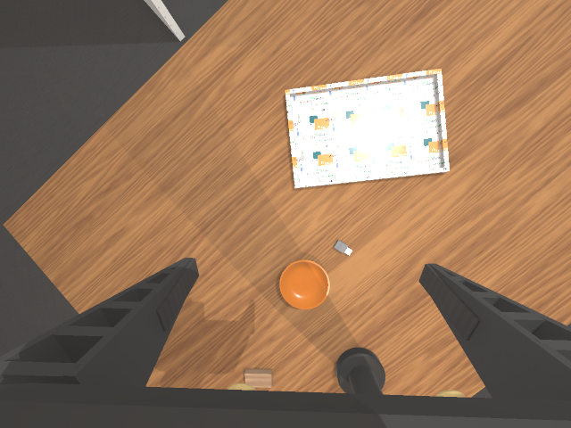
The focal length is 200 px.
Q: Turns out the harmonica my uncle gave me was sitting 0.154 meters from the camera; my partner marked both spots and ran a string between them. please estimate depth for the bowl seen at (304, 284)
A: 0.402 meters
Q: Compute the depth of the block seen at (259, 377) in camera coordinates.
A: 0.402 meters
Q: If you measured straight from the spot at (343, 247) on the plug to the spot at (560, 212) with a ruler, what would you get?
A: 0.4 meters
